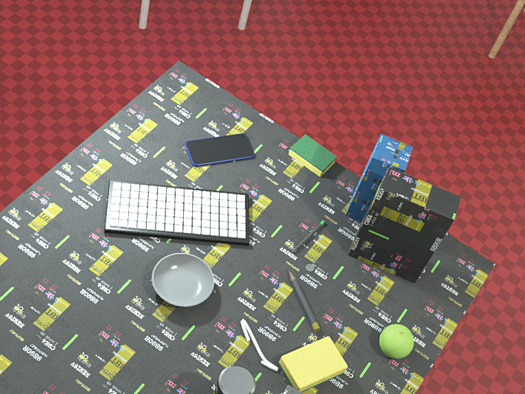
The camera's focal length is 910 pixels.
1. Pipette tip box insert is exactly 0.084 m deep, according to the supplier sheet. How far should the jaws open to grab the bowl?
Roughly 0.12 m
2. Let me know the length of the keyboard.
Roughly 0.3 m
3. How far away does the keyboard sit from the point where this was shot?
Roughly 1.92 m
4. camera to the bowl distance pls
Roughly 1.84 m
